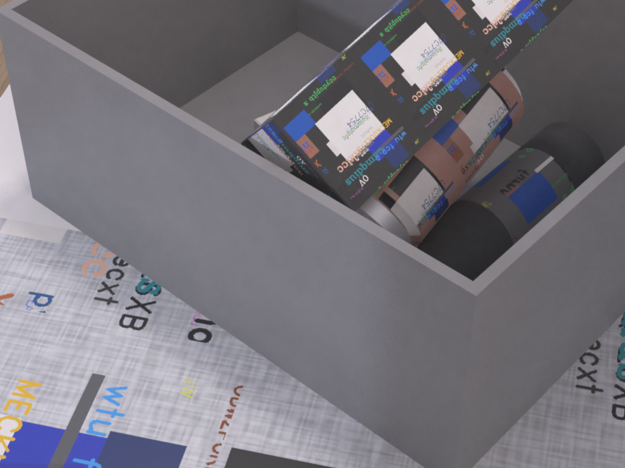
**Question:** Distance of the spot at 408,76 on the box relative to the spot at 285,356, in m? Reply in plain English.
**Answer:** They're about 0.205 m apart.

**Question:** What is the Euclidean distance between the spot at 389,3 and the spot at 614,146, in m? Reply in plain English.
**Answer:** 0.217 m

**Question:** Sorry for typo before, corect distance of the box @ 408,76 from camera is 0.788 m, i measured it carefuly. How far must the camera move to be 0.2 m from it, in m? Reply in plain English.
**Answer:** That comes to 0.588 m.

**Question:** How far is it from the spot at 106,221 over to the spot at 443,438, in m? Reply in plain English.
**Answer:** Straight line: 0.301 m.

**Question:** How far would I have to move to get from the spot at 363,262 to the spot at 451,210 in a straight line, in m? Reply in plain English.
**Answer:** It comes to 0.174 m.

